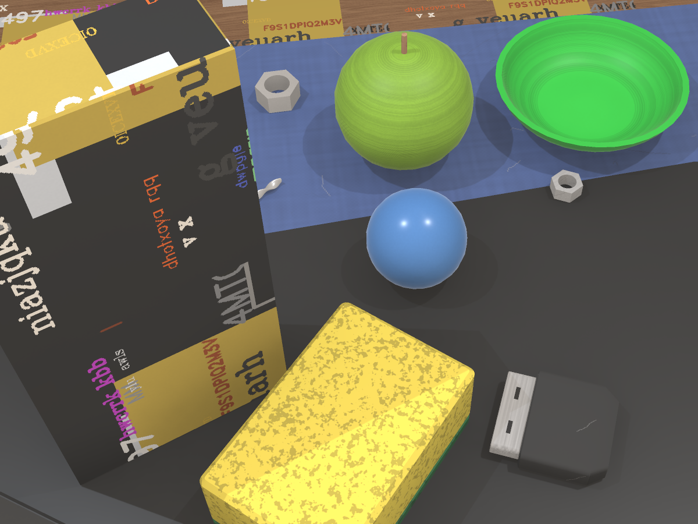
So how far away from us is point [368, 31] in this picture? 147.3 cm
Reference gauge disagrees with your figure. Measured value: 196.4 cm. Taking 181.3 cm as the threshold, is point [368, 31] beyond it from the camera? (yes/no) yes
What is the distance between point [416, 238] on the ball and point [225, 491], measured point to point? 17.2 cm
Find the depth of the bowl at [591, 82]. 68.5 cm
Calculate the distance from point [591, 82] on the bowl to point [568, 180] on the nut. 8.9 cm
